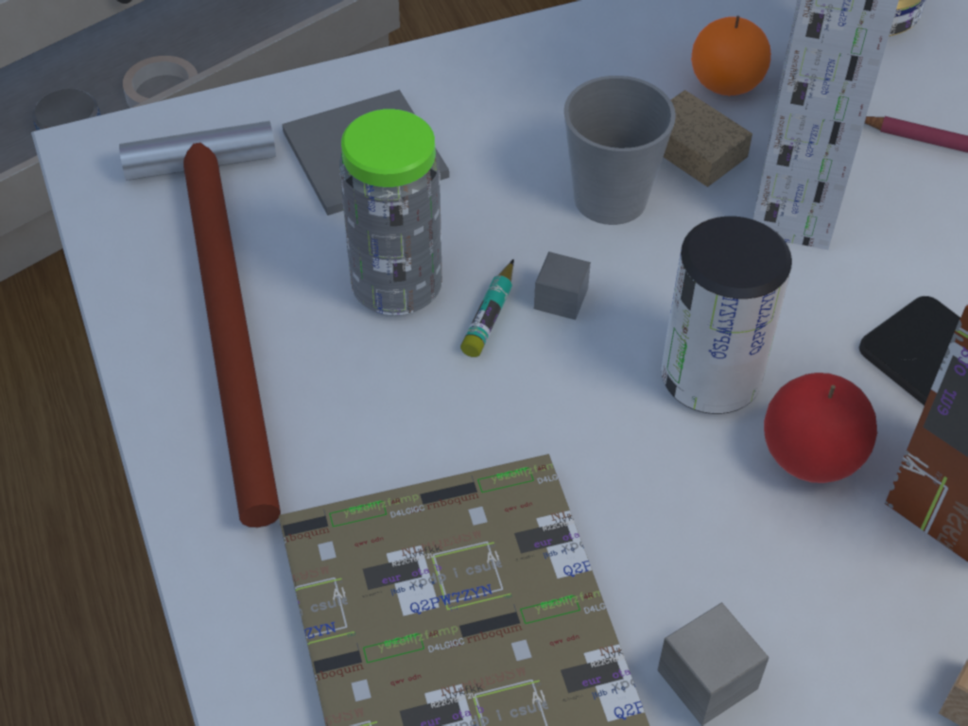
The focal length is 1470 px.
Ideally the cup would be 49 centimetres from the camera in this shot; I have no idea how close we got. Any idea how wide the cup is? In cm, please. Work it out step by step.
Depth ≈ 99.7 cm
Opposite edges: (566, 133), (659, 164)
Size in the image = √((659 − 566)² + (164 − 133)²) = 98 px
Physical size = depth × size in the image ÷ focal length = 99.7 × 98 ÷ 1470 = 6.6 cm
